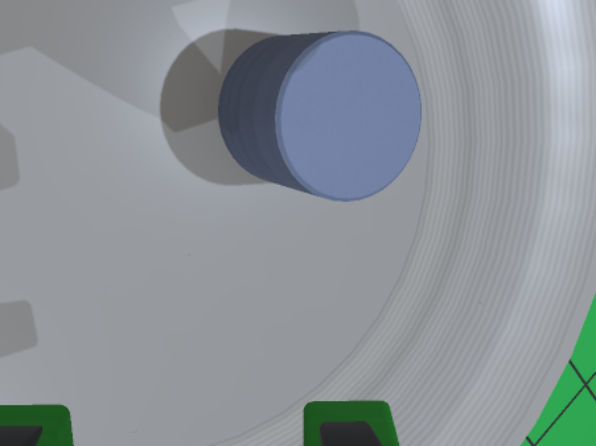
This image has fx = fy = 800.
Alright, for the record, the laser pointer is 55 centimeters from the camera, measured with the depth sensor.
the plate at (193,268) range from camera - 14 centimeters
